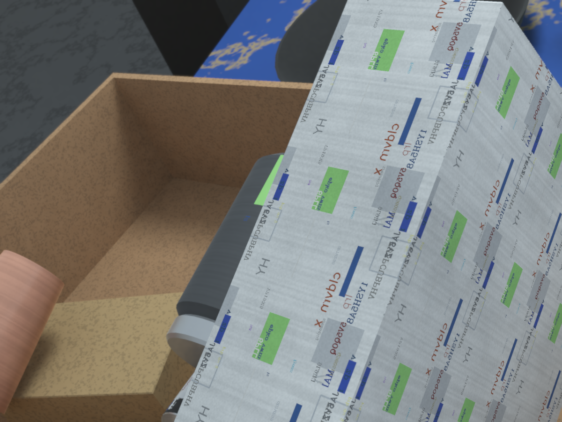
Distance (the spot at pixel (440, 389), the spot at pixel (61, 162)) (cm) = 51.7
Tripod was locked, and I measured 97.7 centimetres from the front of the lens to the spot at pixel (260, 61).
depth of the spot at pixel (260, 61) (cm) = 97.7
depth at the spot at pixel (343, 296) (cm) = 29.5
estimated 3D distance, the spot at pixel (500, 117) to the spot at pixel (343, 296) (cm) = 8.3
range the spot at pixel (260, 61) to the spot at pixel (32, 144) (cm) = 229.8
